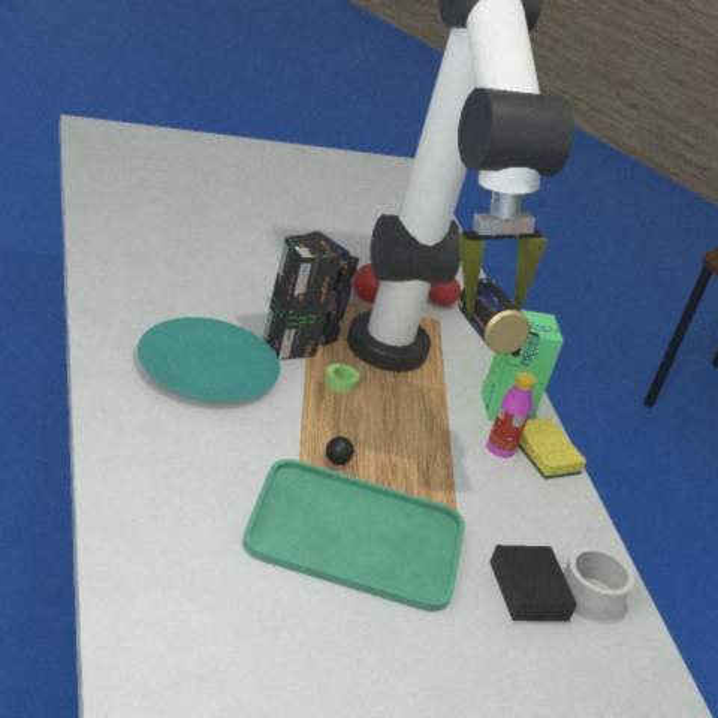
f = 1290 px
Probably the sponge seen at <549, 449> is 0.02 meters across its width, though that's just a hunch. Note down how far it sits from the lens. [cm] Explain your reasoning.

Physical span: about 10.8 cm
Edge pixels: (527, 424), (569, 474)
Apparent span = sqrt((569 - 527)^2 + (474 - 424)^2) = 65 px
Depth = focal length * physical span / apparent span = 1290 * 10.8 / 65 = 214.3 cm
